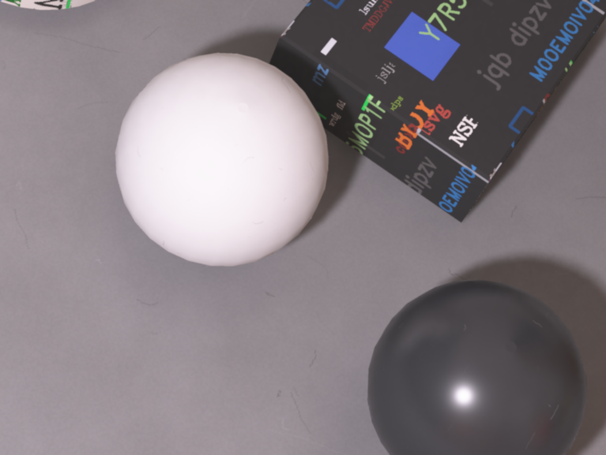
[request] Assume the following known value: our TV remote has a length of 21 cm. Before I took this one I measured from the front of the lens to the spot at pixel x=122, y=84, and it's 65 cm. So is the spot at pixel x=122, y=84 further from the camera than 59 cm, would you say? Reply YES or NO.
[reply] YES
